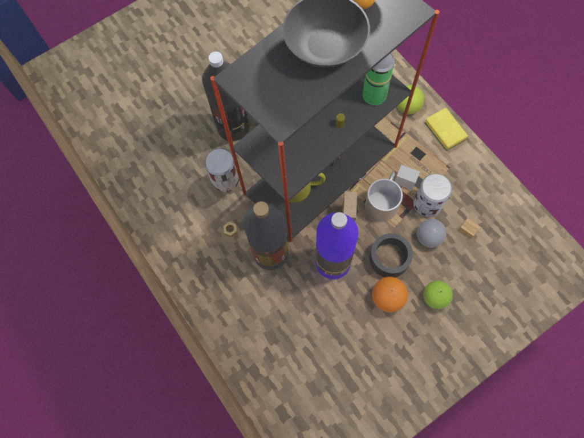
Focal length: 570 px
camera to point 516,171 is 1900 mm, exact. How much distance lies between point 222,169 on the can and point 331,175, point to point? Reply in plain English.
The 3D distance between point 222,169 on the can and point 331,175 comes to 252 mm.
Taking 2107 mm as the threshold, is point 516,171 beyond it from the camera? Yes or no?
No
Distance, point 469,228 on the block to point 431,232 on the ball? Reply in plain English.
A straight line from point 469,228 on the block to point 431,232 on the ball would be 104 mm long.
